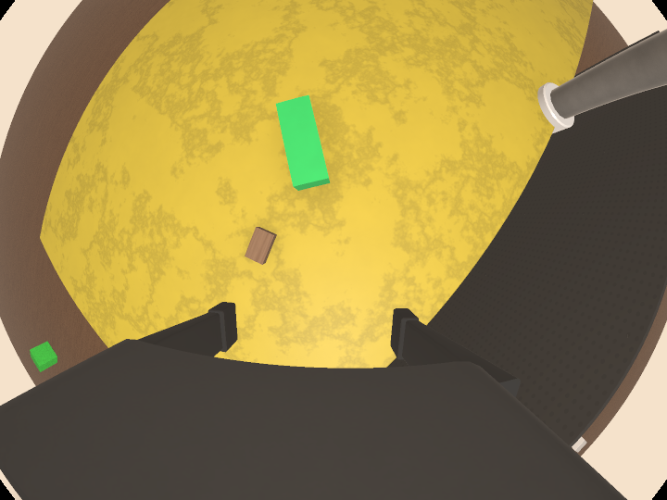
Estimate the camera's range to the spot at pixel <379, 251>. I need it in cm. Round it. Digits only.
32

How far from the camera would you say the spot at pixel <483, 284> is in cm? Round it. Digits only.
66

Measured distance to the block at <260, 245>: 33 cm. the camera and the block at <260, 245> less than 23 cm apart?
Nope

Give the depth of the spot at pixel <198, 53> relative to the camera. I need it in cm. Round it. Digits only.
31

